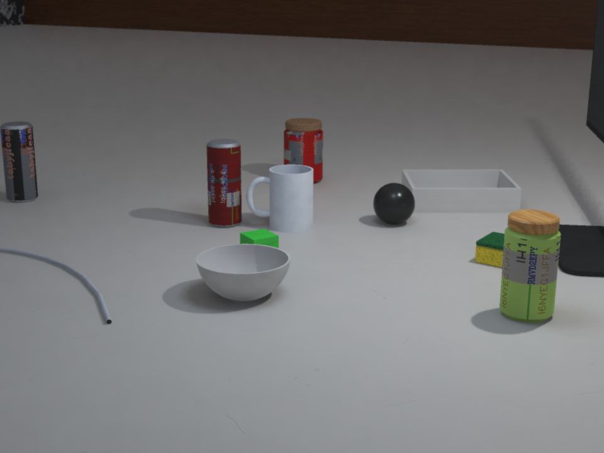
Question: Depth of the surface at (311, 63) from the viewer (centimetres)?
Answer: Around 360.1 cm.

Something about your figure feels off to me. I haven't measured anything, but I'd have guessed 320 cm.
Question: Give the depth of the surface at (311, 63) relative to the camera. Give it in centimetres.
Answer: Around 360.1 cm.

